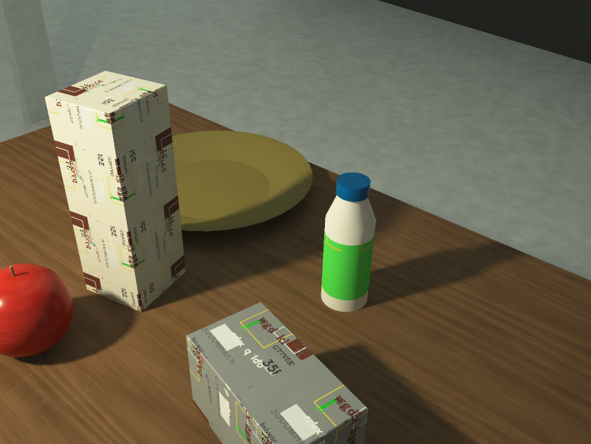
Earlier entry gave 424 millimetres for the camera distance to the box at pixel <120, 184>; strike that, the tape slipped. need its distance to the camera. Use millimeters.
516 millimetres
